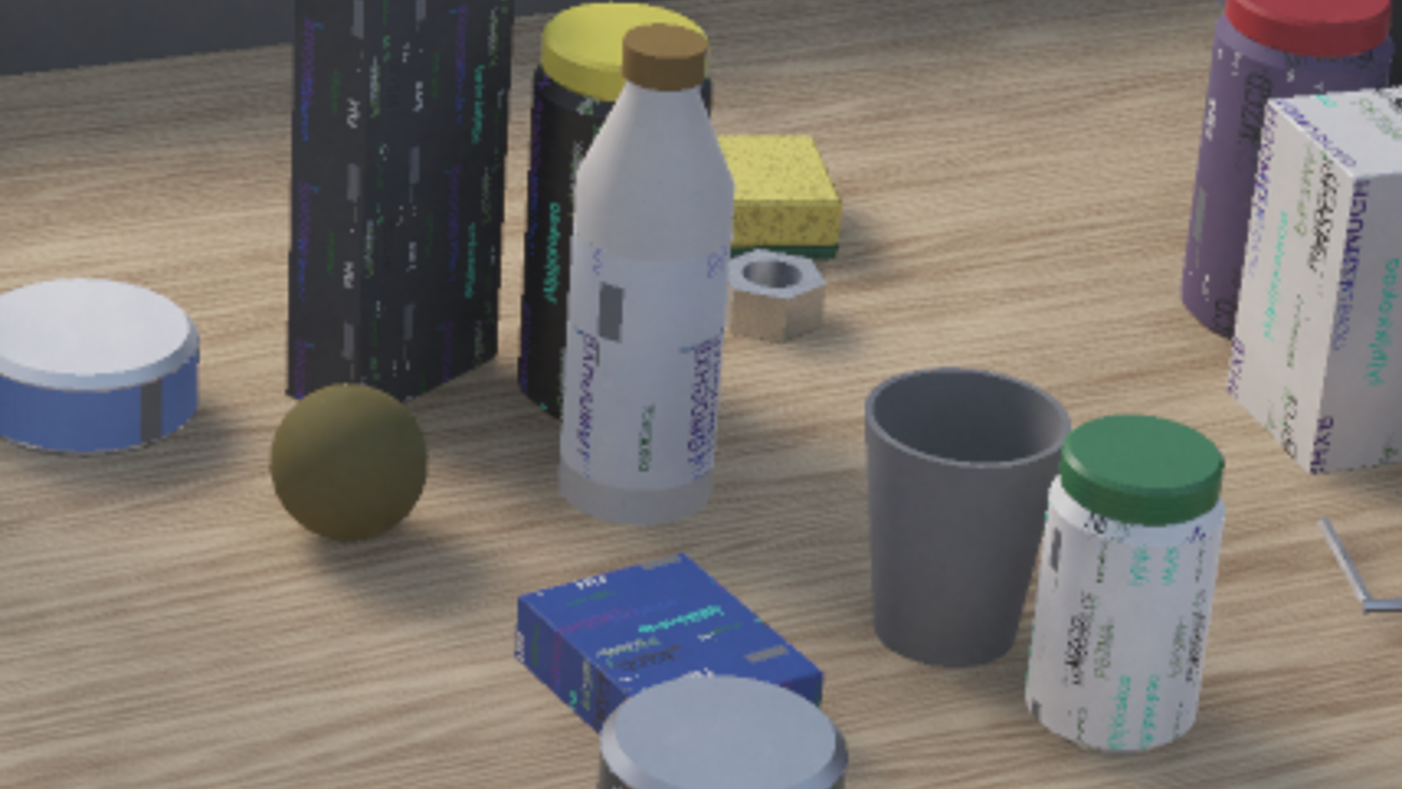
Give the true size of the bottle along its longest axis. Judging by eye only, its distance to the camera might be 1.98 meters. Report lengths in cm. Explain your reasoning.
Distance ≈ 162.2 cm
Edge pixels: (632, 523), (666, 23)
Span in pixels = √((666 - 632)² + (523 - 23)²) = 501 px
Focal length ≈ 4470 px
Physical span = distance · span in pixels / focal length = 162.2 · 501 / 4470 = 18.2 cm
